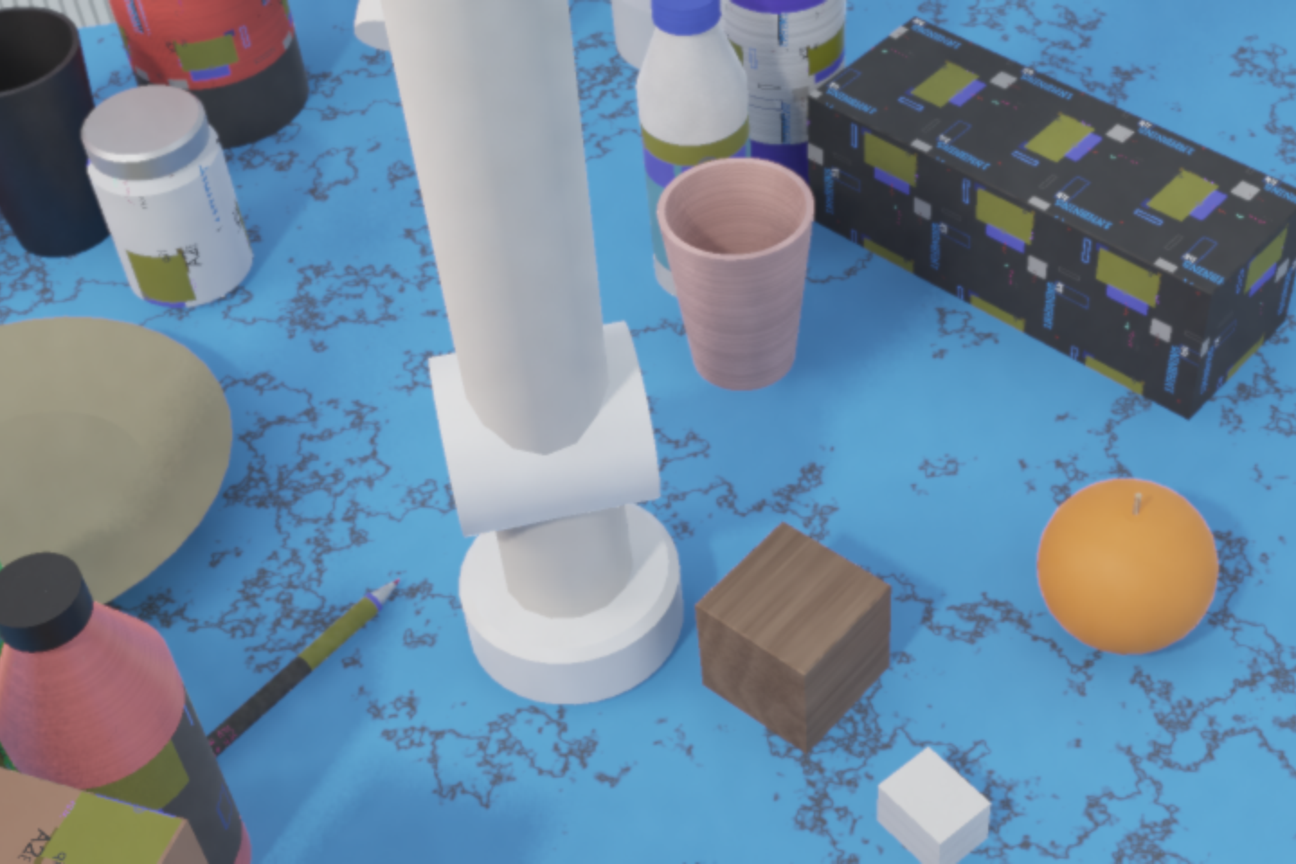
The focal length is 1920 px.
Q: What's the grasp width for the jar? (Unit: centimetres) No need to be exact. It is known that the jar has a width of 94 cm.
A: 94 cm can't be right. It looks like about 6 cm.
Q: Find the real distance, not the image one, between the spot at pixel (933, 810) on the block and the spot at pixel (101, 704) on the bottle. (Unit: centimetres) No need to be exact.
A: 29 cm
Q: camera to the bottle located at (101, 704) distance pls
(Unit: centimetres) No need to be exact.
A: 61 cm
